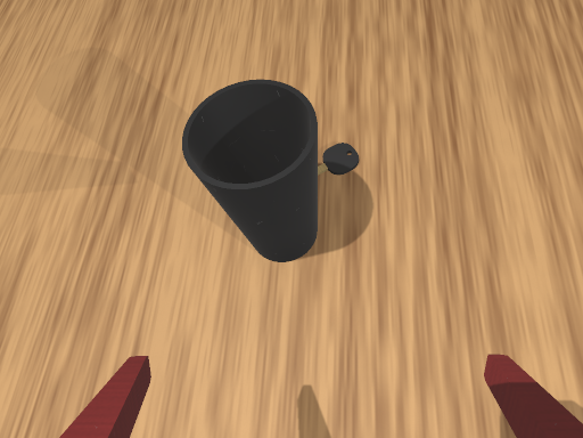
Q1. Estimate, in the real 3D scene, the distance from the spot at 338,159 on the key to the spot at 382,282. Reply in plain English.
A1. Estimated: 0.098 metres.

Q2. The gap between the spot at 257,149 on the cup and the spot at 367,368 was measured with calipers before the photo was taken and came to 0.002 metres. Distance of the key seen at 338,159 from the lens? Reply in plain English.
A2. I'd estimate 0.326 metres.

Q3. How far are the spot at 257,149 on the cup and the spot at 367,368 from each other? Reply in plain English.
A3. That 0.002 metres doesn't fit this picture. I'd estimate 0.144 metres.

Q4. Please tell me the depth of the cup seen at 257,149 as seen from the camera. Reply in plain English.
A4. I'd say 0.268 metres.

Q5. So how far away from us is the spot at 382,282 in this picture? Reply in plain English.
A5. Its depth is about 0.281 metres.

